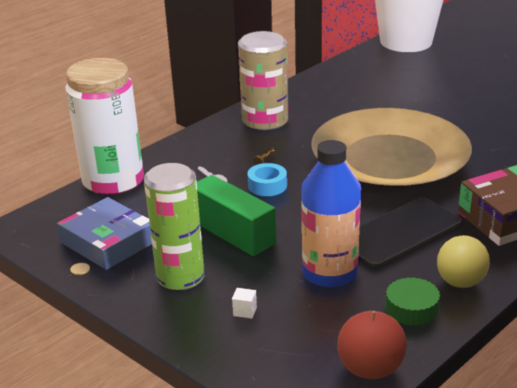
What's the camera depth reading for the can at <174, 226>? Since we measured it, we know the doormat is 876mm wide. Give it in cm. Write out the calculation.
Real size: about 5.1 cm
Edge pixels: (150, 229), (199, 224)
Size in pixels = sqrt((199 - 150)^2 + (229 - 224)^2) = 49 px
Focal length: about 930 px
Distance = focal length * real size / size in pixels = 930 * 5.1 / 49 = 96.8 cm
